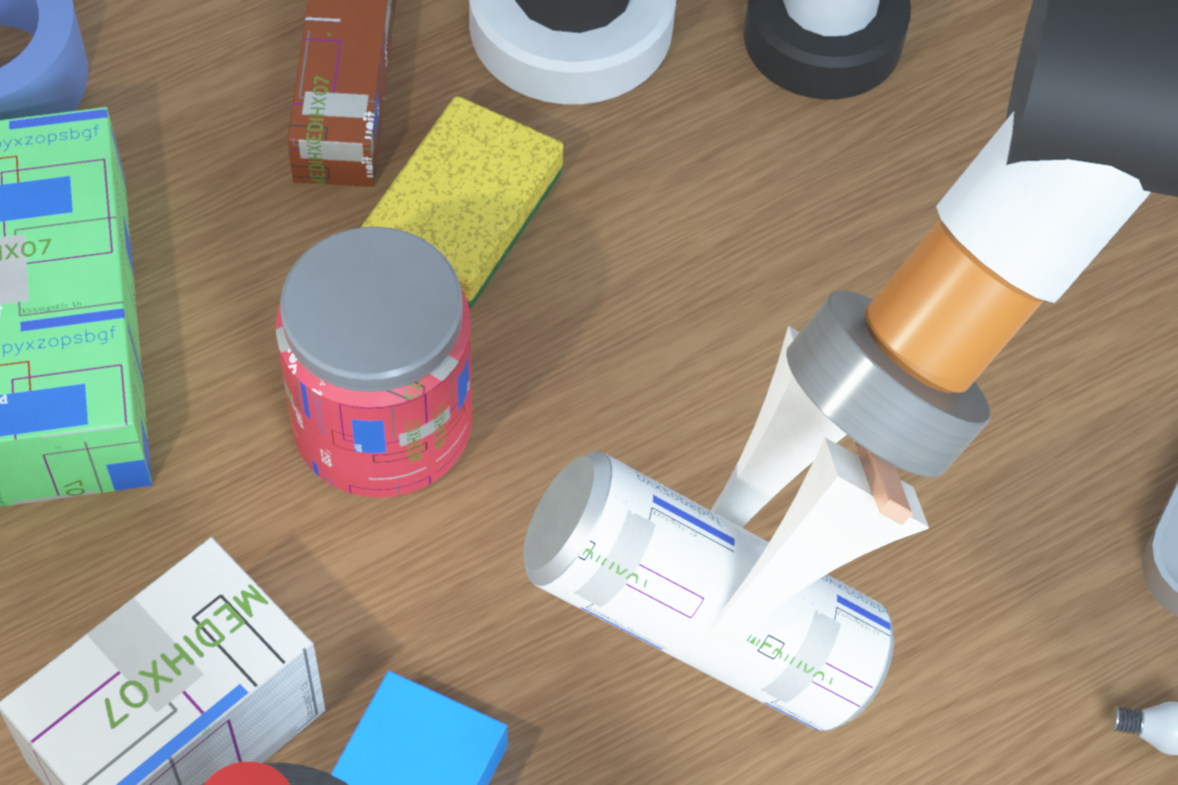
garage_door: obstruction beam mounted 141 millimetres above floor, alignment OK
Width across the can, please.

approx. 52 millimetres

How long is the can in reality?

approx. 140 millimetres

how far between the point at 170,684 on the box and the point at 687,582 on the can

approx. 262 millimetres

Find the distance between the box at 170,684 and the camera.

approx. 906 millimetres

